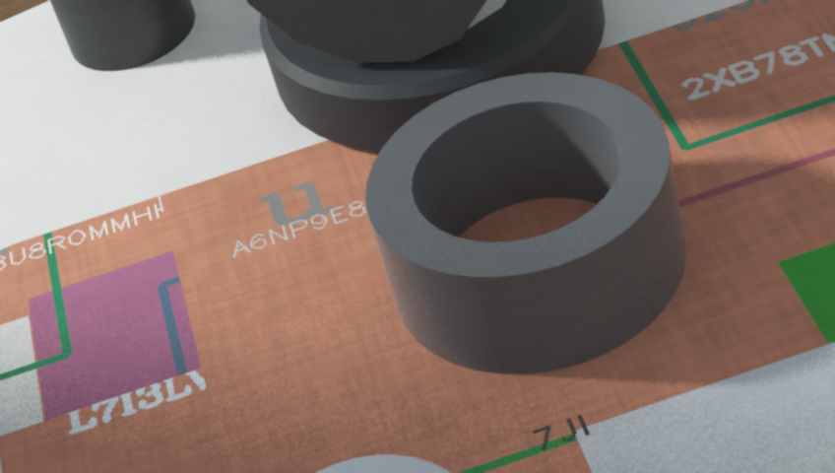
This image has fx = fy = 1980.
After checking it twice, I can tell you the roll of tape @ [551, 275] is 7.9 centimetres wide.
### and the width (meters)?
0.079 meters

